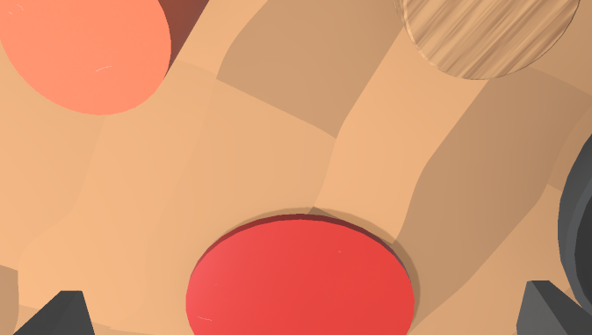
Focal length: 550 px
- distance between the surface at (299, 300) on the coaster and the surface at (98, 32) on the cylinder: 157 mm
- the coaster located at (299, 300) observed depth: 237 mm
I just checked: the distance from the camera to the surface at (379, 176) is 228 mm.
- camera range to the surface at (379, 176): 228 mm
